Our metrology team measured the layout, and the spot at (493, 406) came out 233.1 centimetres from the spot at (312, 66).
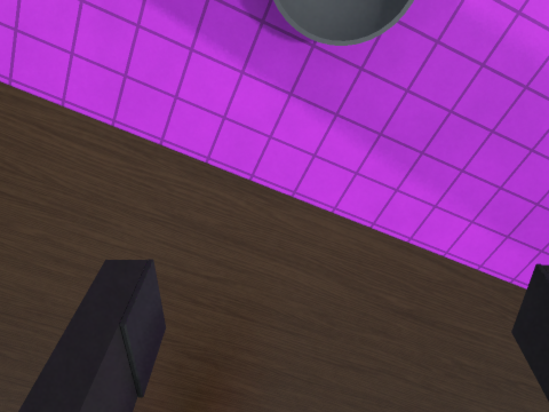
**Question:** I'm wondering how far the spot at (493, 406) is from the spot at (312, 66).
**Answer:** 233.1 centimetres

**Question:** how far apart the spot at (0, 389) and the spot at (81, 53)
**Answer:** 241.9 centimetres

